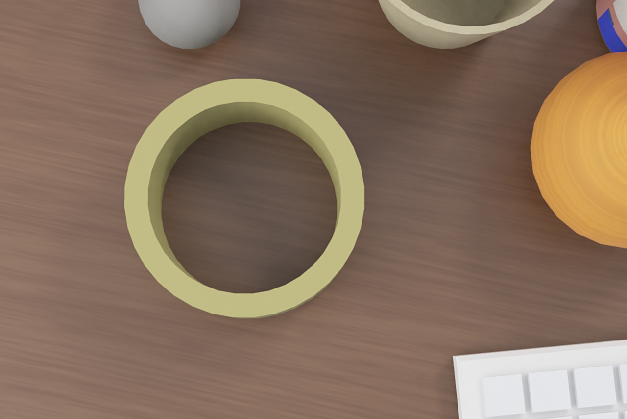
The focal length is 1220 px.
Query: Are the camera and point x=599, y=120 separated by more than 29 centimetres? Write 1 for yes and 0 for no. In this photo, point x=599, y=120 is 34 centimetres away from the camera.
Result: 1
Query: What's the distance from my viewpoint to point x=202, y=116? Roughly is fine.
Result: Along the camera's viewing axis, point x=202, y=116 is 36 centimetres out.
